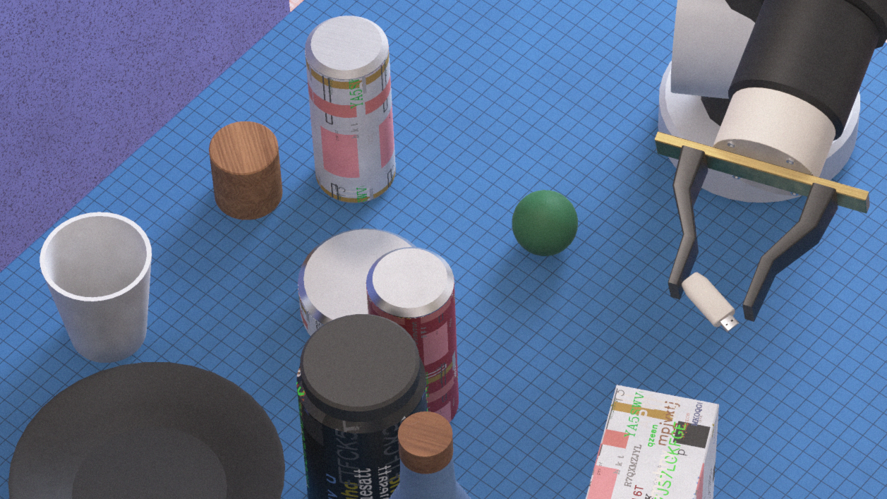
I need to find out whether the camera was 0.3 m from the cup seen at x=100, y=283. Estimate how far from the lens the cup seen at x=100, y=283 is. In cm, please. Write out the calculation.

Real span ~ 6.2 cm
Edge pixels: (49, 287), (149, 287)
Span in the image = 149 - 49 = 100 px
Focal length ~ 3580 px
Depth = focal length * real span / span in the image = 3580 * 6.2 / 100 = 222.0 cm
